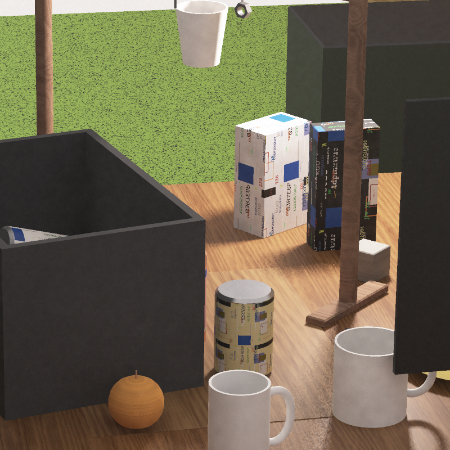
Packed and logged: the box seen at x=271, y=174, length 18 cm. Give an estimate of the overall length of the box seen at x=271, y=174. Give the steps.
Real size = 18.0 cm (from the question)
No estimate is needed, so the answer is 18.0 cm.
